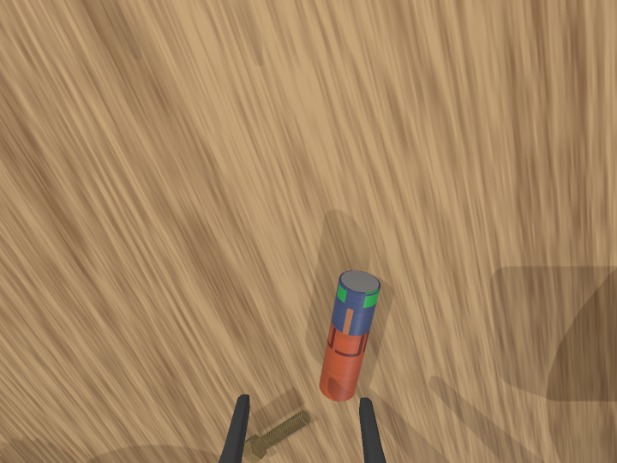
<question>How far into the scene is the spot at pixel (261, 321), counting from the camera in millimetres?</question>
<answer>approx. 161 millimetres</answer>
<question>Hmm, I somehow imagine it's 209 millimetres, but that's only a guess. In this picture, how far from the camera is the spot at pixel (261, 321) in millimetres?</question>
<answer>approx. 161 millimetres</answer>
